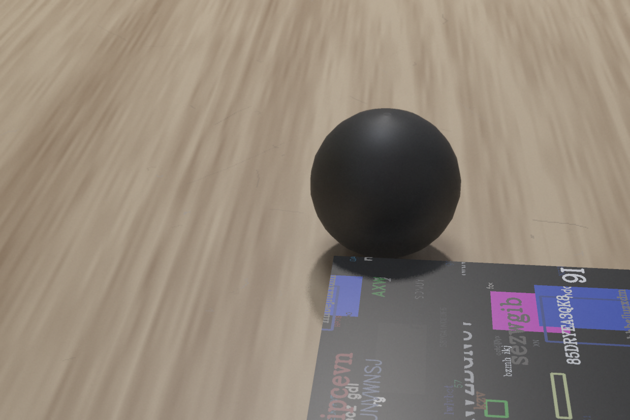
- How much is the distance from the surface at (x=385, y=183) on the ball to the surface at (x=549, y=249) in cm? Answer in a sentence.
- They're about 6.1 centimetres apart.
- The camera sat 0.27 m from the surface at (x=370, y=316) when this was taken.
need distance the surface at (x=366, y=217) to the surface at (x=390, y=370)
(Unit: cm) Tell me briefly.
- Straight line: 5.6 centimetres.
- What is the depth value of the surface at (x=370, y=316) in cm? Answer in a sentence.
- It's 27 centimetres away.
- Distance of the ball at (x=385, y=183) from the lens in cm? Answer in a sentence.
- The depth is 29.2 centimetres.
